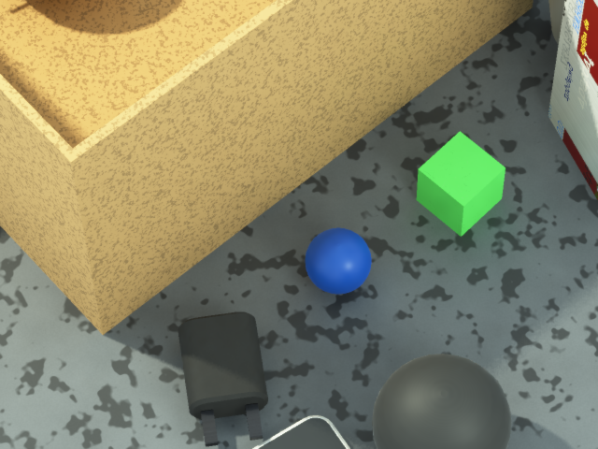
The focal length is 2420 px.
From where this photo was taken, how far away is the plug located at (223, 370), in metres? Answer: Roughly 1.183 m.
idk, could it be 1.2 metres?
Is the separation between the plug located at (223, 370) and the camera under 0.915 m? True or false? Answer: False.
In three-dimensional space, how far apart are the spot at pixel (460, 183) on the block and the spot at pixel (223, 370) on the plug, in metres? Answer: Roughly 0.155 m.
